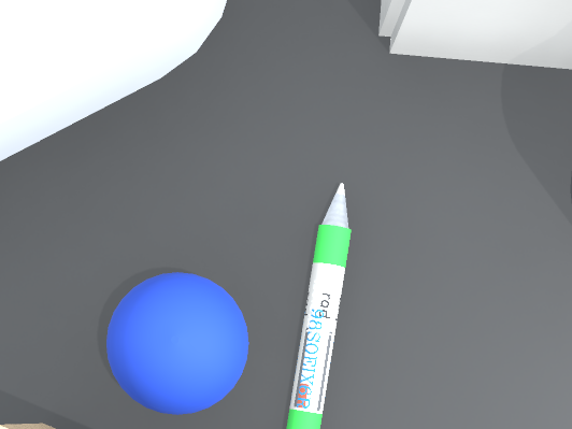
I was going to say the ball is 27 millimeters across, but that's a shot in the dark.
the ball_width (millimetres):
37
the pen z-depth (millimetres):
399
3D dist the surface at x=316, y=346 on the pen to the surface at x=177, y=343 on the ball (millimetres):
47
